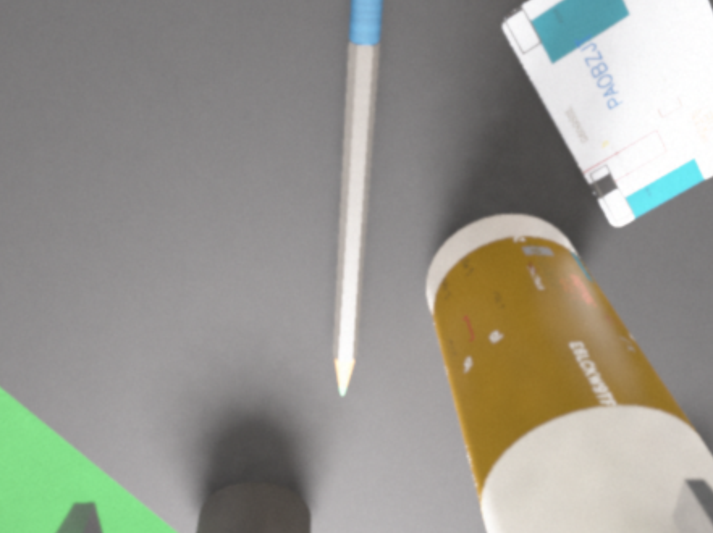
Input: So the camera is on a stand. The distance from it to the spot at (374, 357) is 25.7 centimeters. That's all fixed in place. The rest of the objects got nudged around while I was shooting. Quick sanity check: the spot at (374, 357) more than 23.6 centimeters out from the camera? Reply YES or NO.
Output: YES
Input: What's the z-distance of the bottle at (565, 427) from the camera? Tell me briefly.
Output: That's 14.8 centimeters.
